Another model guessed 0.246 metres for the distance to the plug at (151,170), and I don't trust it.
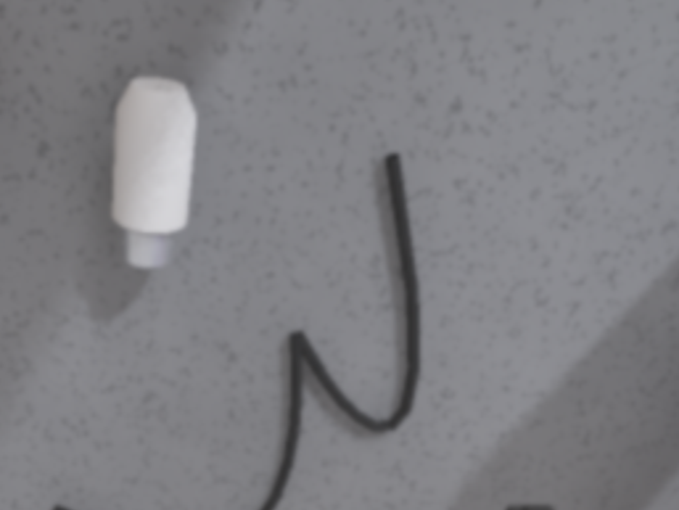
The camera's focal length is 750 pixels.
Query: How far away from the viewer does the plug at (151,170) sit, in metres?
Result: 0.191 metres
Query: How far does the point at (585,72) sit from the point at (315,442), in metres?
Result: 0.144 metres
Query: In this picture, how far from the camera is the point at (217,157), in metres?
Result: 0.215 metres
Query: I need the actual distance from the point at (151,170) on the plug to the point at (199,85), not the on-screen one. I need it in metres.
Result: 0.029 metres
